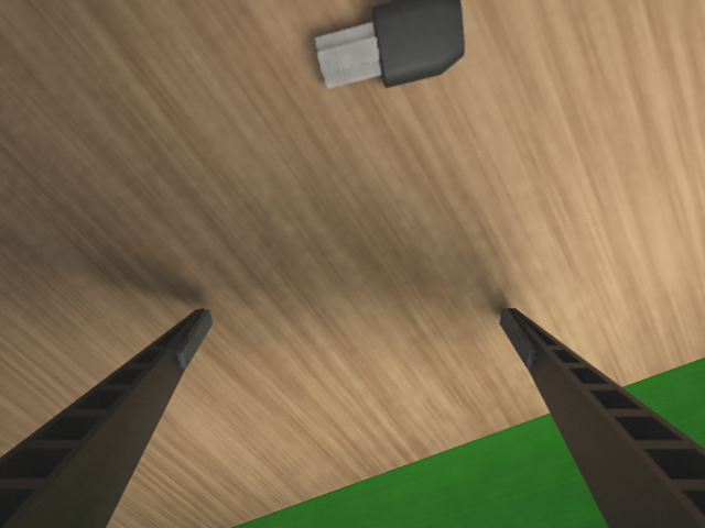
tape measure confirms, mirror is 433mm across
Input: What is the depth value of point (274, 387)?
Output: 154mm
